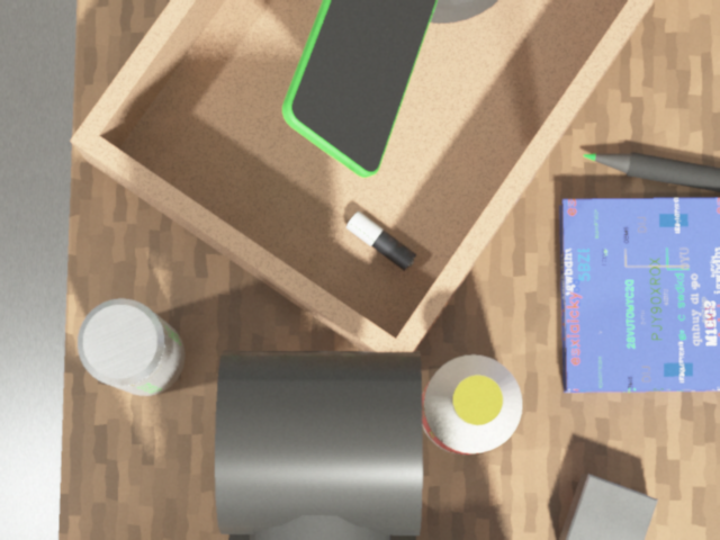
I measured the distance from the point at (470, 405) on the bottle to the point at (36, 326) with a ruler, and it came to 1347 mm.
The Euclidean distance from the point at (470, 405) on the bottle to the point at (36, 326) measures 1347 mm.
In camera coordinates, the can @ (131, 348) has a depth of 1283 mm.
